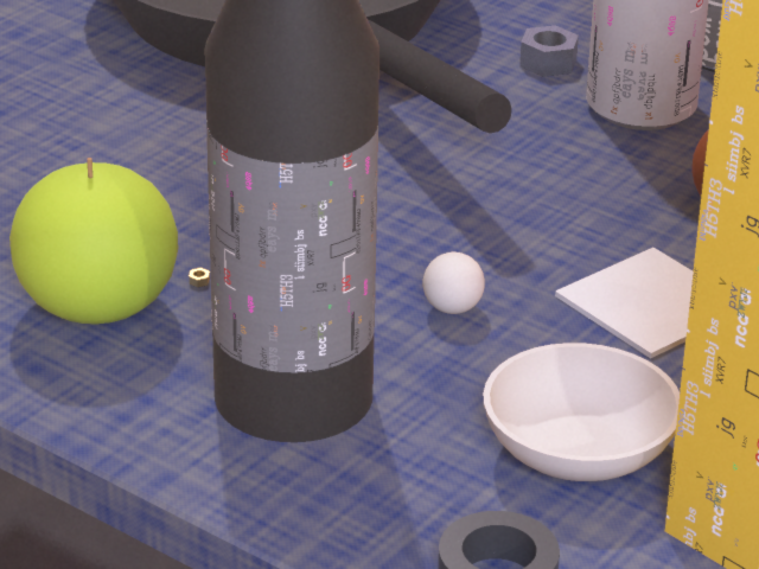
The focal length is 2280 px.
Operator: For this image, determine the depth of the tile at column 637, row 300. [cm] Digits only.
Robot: 116.7
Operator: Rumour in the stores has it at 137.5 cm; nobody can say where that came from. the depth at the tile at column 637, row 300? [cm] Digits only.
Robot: 116.7
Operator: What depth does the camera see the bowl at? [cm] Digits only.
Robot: 108.3
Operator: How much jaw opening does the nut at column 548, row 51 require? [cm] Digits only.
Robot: 3.4
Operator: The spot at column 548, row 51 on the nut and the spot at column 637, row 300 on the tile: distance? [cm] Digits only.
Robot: 25.2
